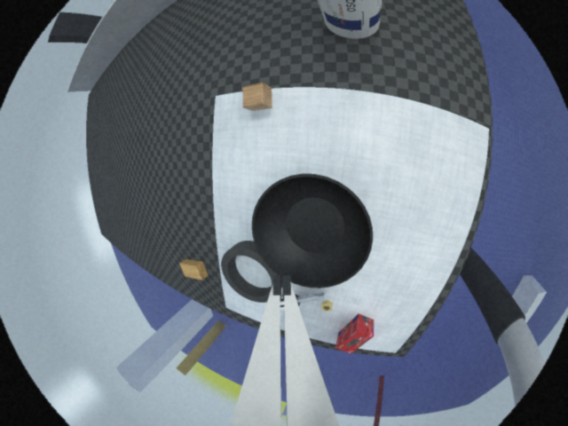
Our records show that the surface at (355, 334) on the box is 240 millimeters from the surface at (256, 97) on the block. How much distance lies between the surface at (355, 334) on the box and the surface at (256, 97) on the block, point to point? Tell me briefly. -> The answer is 240 millimeters.
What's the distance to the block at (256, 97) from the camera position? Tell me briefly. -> 128 millimeters from the camera.
